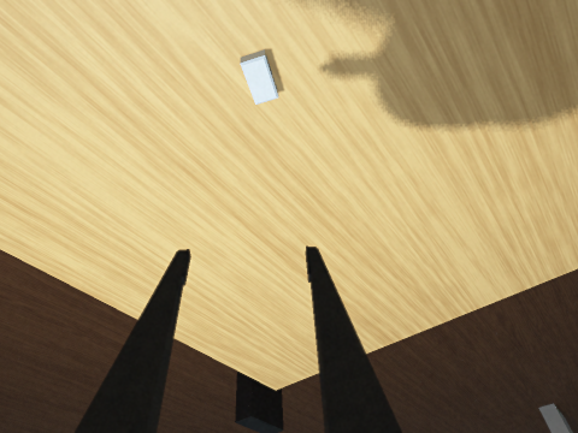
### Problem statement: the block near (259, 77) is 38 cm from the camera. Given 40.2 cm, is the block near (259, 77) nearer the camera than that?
yes

